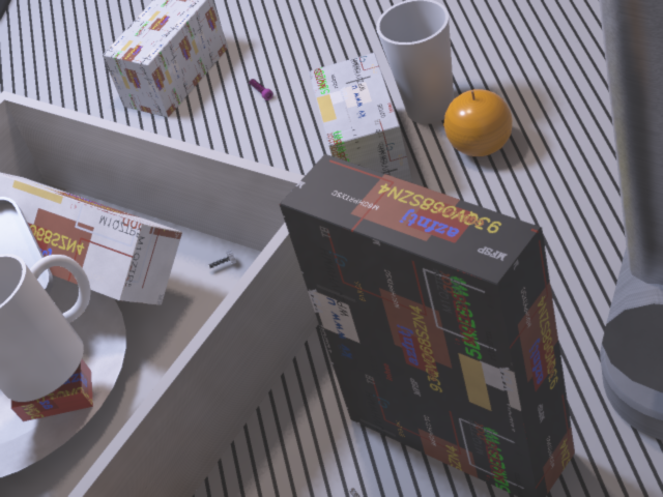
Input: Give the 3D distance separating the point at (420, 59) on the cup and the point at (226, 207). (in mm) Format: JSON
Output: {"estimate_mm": 239}
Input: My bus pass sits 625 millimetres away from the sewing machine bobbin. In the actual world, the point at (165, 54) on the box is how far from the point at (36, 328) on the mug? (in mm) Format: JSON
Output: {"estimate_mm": 443}
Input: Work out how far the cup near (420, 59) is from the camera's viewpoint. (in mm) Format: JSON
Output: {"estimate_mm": 1368}
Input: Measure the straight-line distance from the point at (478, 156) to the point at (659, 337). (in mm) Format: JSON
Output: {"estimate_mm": 396}
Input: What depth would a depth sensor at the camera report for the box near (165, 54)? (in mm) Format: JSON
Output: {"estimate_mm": 1504}
